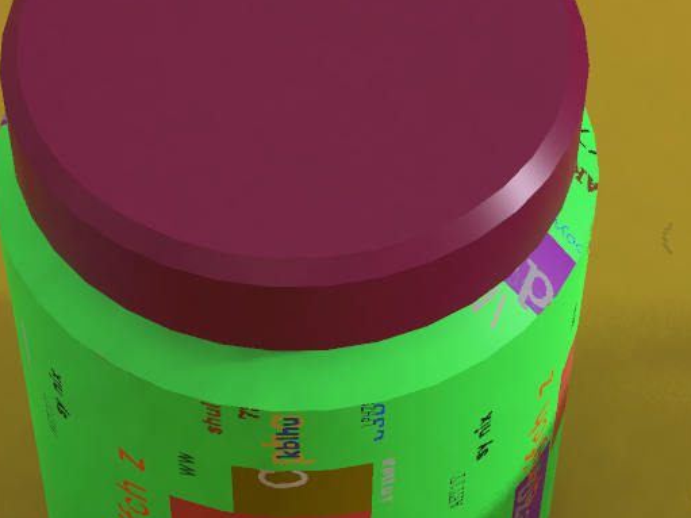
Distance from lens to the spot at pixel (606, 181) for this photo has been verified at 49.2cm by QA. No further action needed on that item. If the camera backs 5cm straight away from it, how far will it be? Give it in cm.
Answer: 54.2
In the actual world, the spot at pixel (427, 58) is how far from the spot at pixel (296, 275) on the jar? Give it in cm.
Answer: 4
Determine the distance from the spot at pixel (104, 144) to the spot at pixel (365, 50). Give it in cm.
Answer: 3.9
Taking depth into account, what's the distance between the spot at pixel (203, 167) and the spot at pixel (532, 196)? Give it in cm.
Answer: 4.4
